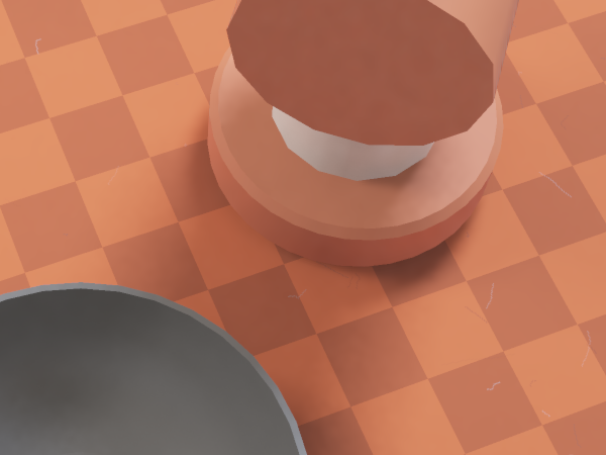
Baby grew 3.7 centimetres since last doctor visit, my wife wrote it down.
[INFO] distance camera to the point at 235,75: 71.6 centimetres
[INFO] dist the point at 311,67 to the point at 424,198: 12.3 centimetres
